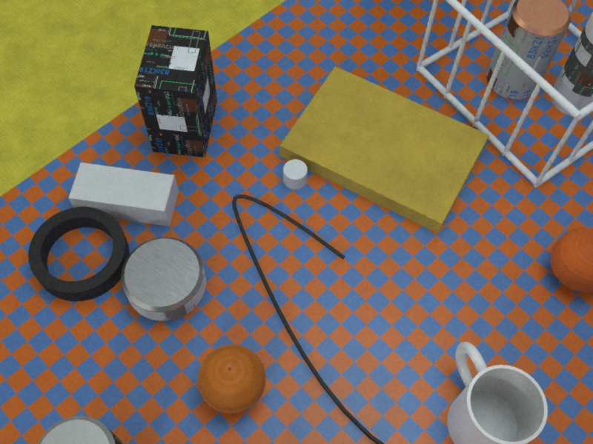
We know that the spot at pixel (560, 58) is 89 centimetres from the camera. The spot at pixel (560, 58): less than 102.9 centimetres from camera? yes
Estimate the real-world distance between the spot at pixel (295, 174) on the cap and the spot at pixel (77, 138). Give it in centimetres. 104.1
